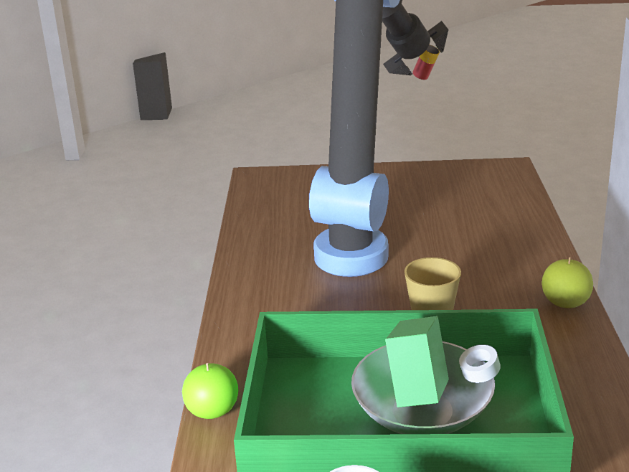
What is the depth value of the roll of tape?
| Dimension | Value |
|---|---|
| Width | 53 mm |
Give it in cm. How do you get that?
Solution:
Physical size = 5.3 cm, as given
Endpoints: (462, 369), (498, 357)
Apparent size = √((498 − 462)² + (369 − 357)²) = 38 px
Focal length ≈ 930 px
Distance = focal length × physical size ÷ apparent size = 930 × 5.3 ÷ 38 = 129.7 cm
